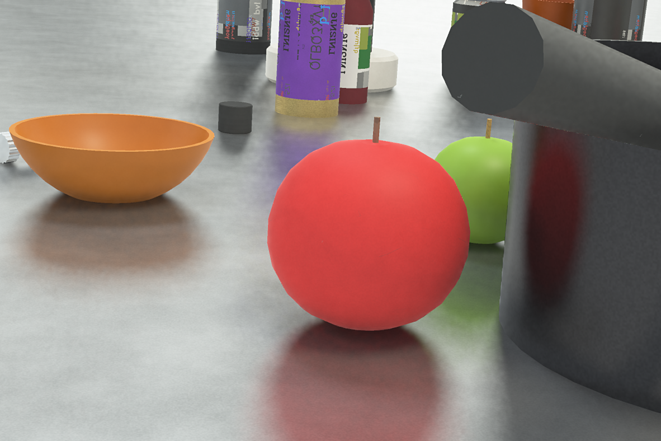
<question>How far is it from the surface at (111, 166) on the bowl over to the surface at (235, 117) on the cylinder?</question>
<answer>10.2 inches</answer>
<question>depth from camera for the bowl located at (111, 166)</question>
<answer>22.7 inches</answer>
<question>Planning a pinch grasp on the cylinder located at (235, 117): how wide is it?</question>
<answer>1 inch</answer>
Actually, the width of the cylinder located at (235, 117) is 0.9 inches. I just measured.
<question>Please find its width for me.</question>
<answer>0.9 inches</answer>
